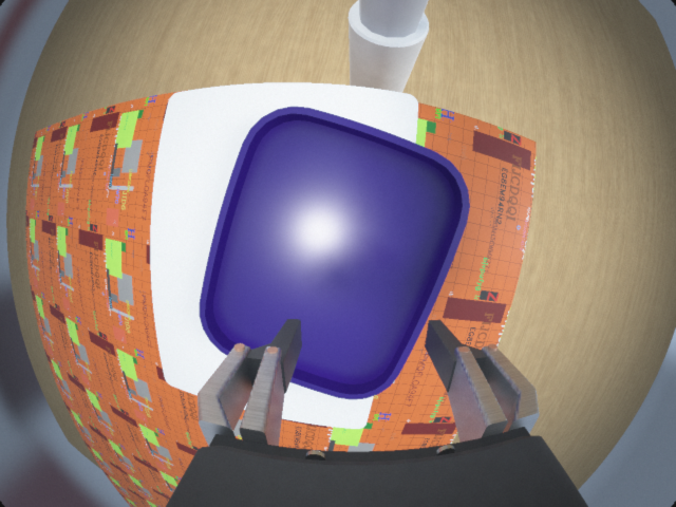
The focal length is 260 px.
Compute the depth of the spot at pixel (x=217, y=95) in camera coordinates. Around 24cm.
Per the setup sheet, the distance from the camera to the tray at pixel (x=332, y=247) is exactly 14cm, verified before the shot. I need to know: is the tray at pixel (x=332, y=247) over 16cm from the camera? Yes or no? No.
